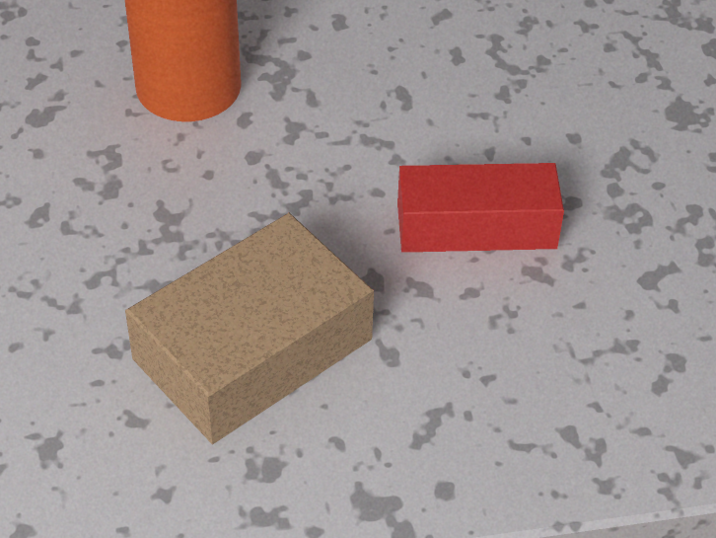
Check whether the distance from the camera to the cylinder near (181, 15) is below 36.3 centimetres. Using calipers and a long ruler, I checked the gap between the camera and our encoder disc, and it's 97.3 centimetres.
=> No.
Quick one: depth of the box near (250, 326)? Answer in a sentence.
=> The depth is 48 centimetres.
